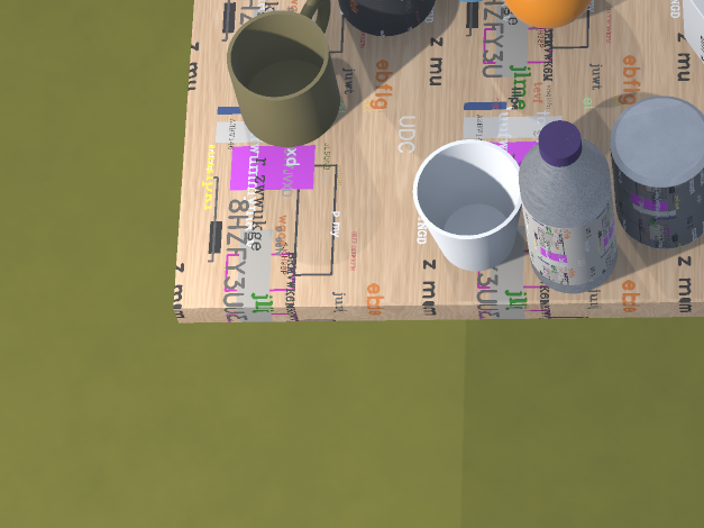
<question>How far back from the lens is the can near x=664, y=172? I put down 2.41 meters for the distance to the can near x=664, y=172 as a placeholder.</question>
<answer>Roughly 2.46 meters.</answer>
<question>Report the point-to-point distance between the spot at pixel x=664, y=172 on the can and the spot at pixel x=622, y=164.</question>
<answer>Close to 0.03 meters.</answer>
